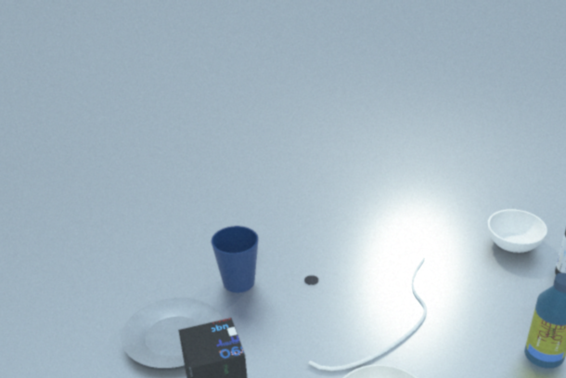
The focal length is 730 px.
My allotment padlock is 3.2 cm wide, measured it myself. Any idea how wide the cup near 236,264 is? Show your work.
Depth ~ 122.0 cm
Edges: (215, 259), (256, 259)
Apparent size = 256 - 215 = 41 px
True size = depth * apparent size / focal length = 122.0 * 41 / 730 = 6.9 cm
